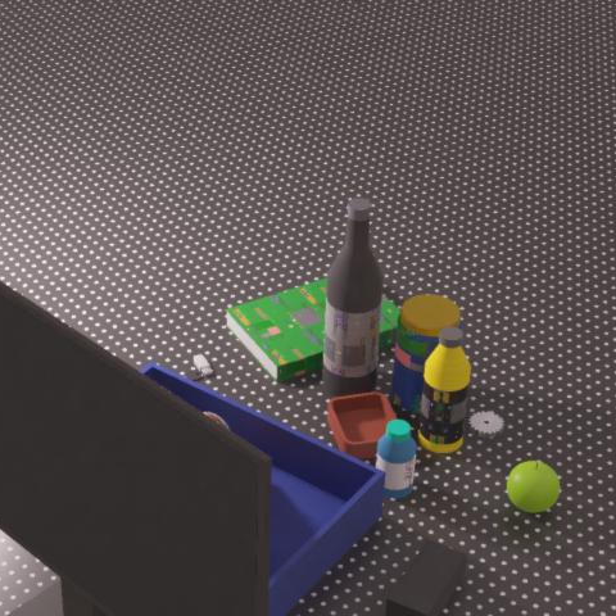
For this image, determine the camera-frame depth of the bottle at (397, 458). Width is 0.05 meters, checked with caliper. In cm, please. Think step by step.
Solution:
Physical size = 5.0 cm, as given
Edges: (376, 458), (415, 458)
Size in pixels = 415 - 376 = 39 px
Focal length ≈ 1640 px
Depth = focal length · physical size / size in pixels = 1640 · 5.0 / 39 = 210.3 cm
